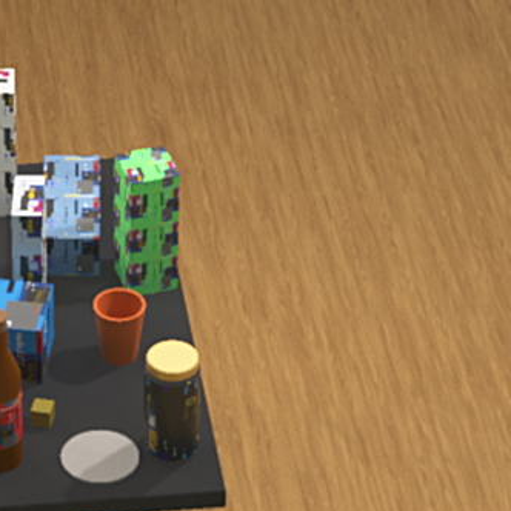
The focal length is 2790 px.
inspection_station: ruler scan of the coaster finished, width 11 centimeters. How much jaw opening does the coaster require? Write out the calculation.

True span = 11.0 cm, as given
Answer: 11.0 cm
